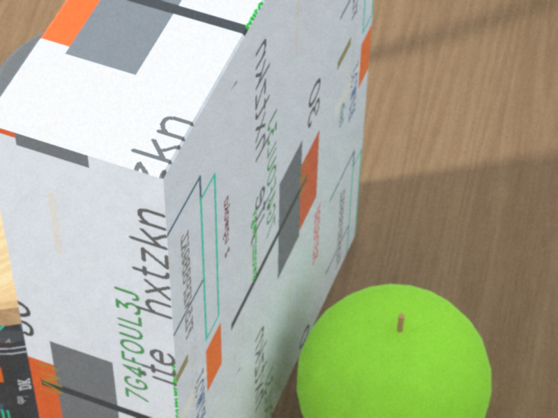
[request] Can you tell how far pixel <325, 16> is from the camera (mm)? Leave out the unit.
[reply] 616
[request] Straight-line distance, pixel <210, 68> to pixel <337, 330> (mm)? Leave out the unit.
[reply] 208
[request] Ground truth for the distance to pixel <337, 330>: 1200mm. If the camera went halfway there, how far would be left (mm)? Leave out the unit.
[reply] 600
